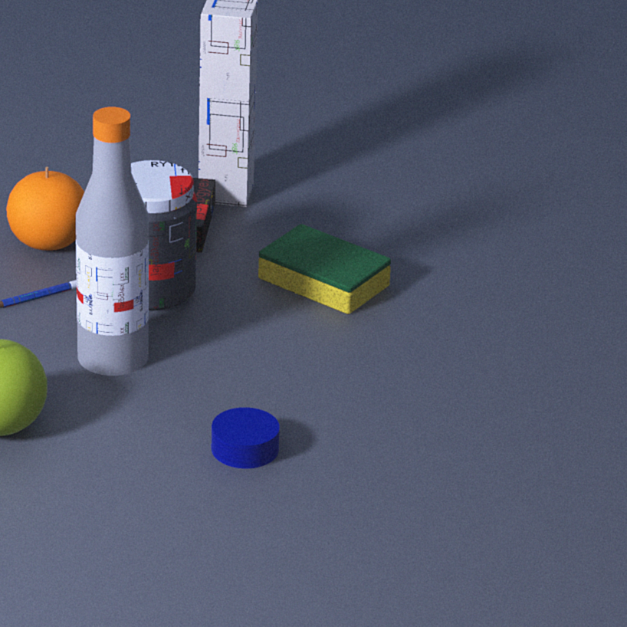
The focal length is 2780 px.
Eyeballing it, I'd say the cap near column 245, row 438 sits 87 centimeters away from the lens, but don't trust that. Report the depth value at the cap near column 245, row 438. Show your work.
Physical span ≈ 5.3 cm
Edge pixels: (211, 438), (278, 438)
Span in pixels = 278 − 211 = 67 px
Depth = focal length × physical span / span in pixels = 2780 × 5.3 / 67 = 219.9 cm
